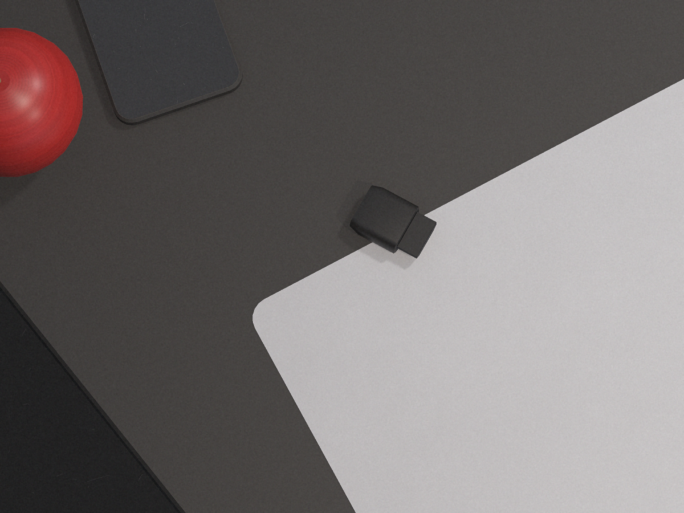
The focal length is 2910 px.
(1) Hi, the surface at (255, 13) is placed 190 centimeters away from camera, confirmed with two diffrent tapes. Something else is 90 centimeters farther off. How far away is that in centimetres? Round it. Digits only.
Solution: 280
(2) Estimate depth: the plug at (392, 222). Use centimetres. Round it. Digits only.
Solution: 185
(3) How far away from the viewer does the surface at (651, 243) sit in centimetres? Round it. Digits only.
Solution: 186
